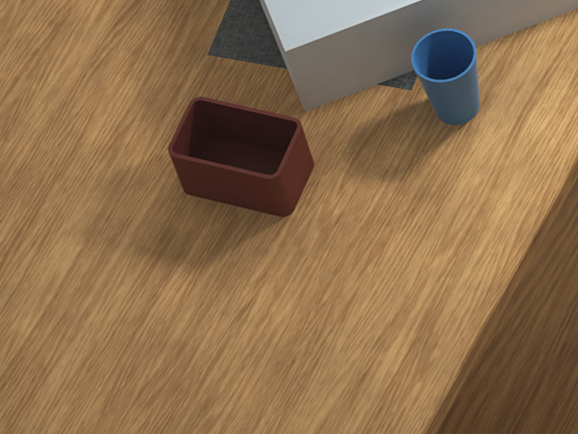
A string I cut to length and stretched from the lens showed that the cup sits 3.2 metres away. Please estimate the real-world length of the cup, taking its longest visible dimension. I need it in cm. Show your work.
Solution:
Depth ≈ 320.0 cm (given)
Edge pixels: (442, 28), (448, 123)
Size in pixels = √((448 − 442)² + (123 − 28)²) = 95 px
Focal length ≈ 3460 px
Physical size = depth × size in pixels / focal length = 320.0 × 95 / 3460 = 8.8 cm
